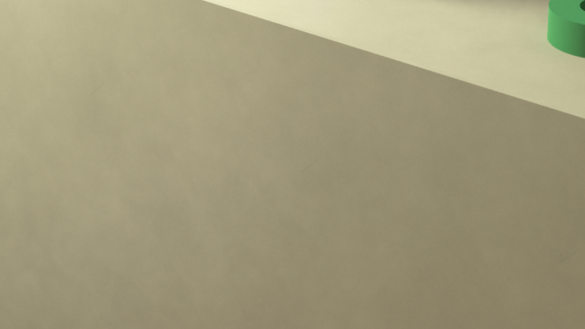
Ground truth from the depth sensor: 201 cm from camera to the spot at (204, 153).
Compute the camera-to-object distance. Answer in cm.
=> It's 201 cm, as stated.
